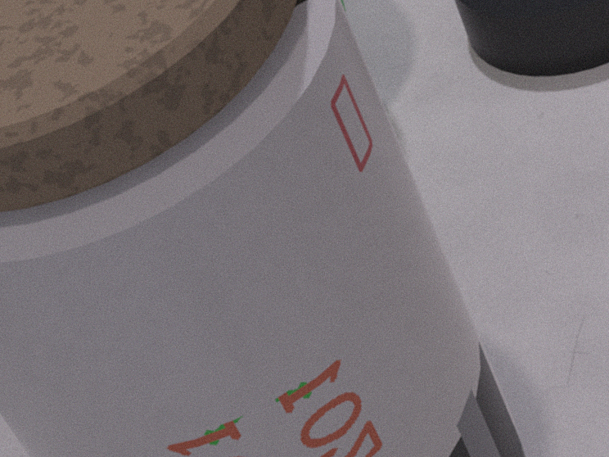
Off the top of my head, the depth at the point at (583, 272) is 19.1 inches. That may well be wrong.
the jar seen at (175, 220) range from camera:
10.2 inches
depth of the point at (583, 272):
15.4 inches
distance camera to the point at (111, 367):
10.8 inches
